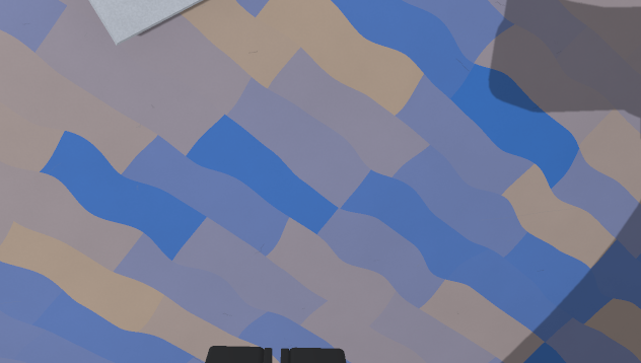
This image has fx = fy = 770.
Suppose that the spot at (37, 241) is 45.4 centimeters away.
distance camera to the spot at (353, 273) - 50.9 centimeters
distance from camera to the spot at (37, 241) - 45.4 centimeters
